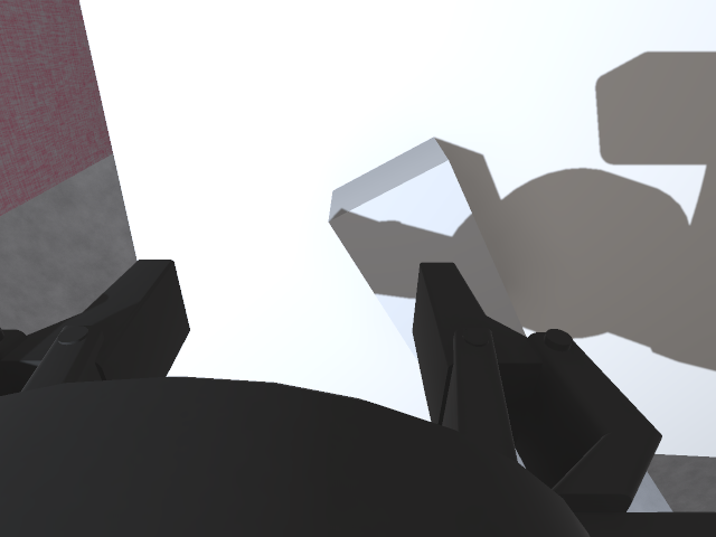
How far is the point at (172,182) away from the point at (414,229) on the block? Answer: The distance is about 11.8 centimeters.
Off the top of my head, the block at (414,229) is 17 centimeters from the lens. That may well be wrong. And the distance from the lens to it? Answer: That's 17.3 centimeters.
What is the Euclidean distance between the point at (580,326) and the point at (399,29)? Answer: Around 19 centimeters.
